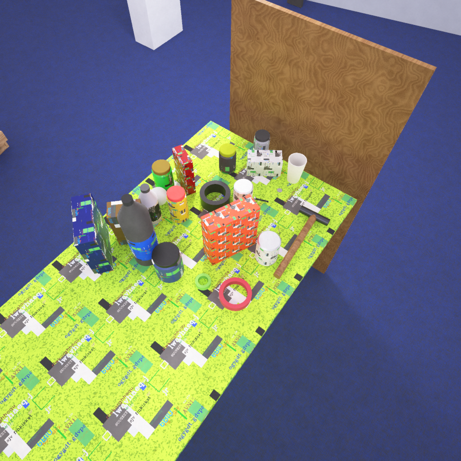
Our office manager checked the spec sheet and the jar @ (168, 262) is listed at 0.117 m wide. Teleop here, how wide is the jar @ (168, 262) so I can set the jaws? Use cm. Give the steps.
Physical size = 11.7 cm (given)
No estimate is needed, so the answer is 11.7 cm.
